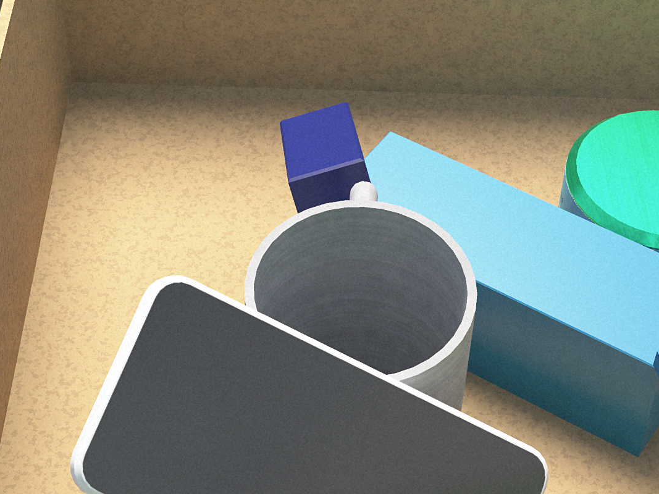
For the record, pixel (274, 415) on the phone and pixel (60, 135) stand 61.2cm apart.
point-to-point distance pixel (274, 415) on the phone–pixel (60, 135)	61.2cm.
